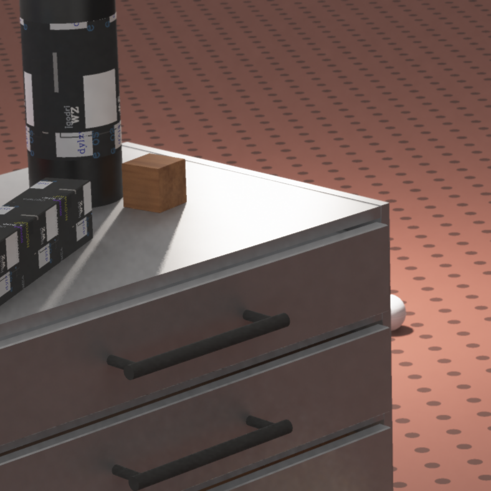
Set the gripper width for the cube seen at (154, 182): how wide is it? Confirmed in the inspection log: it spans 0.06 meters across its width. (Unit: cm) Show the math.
True size = 6.0 cm (given)
No estimate is needed, so the answer is 6.0 cm.
